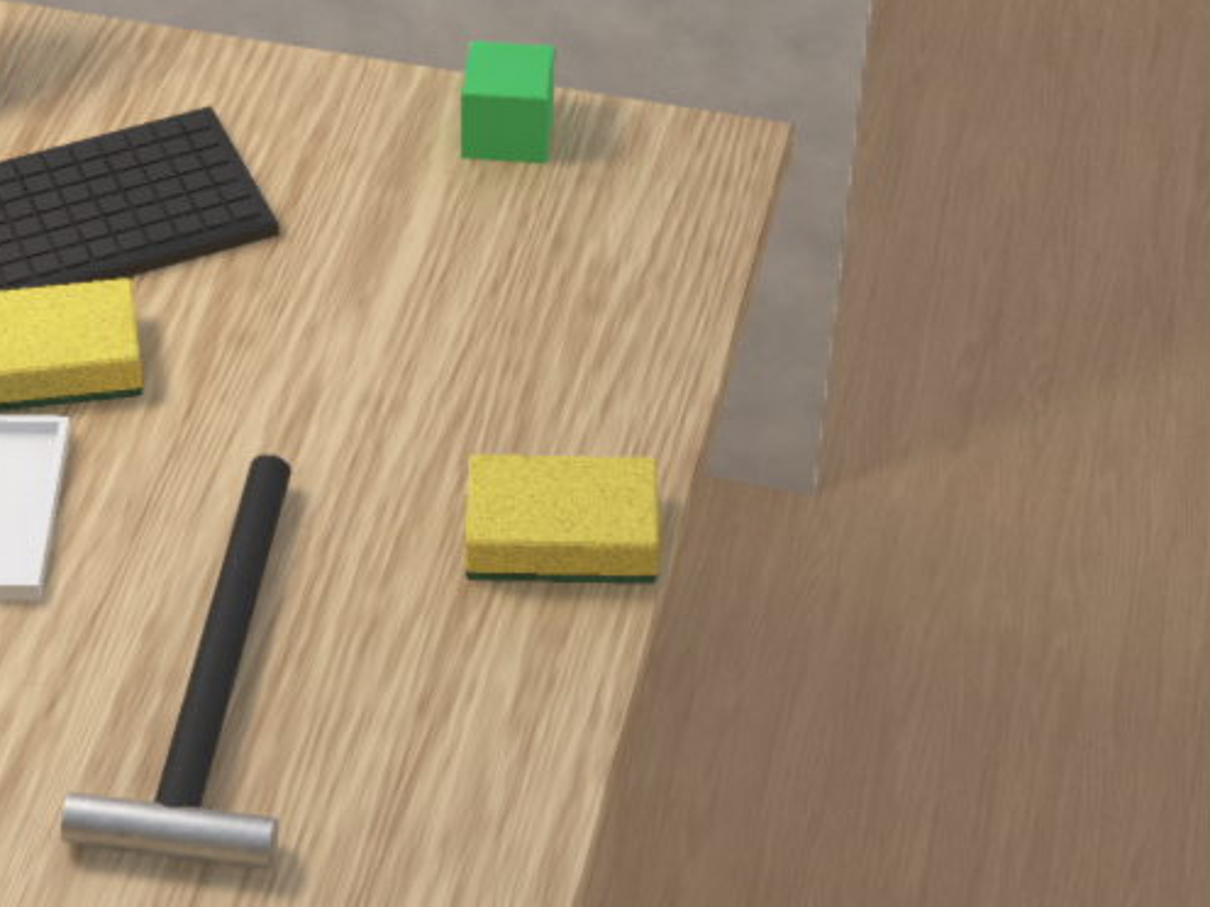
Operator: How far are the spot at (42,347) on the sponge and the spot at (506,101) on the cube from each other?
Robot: 0.35 m
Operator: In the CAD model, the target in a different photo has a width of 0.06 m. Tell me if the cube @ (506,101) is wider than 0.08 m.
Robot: no
